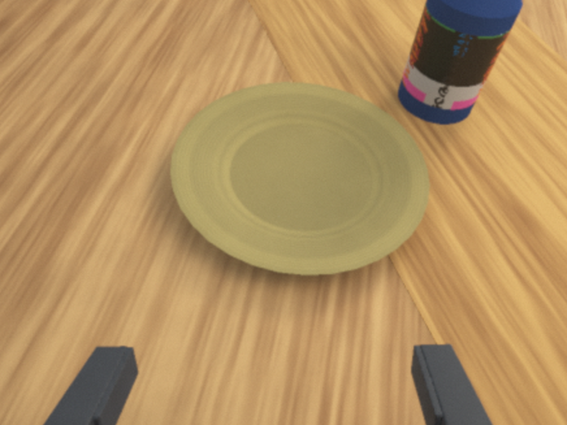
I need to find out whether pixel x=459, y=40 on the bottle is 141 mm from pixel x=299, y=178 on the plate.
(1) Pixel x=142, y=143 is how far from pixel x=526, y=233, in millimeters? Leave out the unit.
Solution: 262
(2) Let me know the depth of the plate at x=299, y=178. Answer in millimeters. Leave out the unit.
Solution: 306
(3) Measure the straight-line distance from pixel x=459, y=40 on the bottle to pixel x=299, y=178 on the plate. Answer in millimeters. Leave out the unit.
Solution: 138
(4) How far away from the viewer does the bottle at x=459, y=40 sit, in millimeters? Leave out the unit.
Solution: 301
